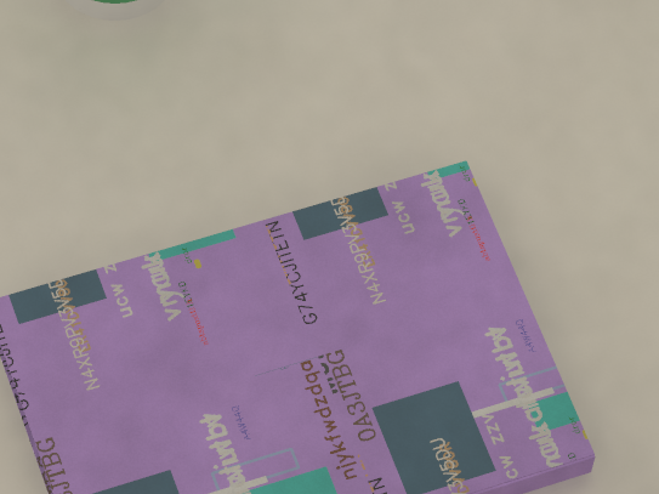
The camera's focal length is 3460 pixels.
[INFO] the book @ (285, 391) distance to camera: 1.52 m
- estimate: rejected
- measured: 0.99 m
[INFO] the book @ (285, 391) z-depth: 0.99 m
